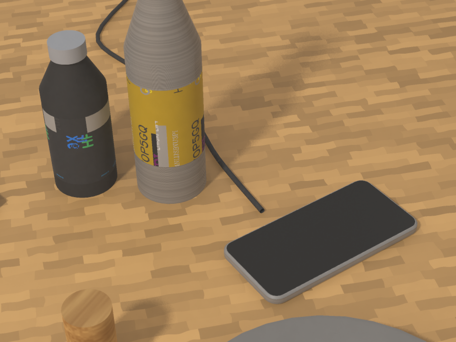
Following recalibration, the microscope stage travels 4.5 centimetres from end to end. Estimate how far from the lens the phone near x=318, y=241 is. 70.5 centimetres
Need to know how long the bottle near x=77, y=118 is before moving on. 14.5 centimetres
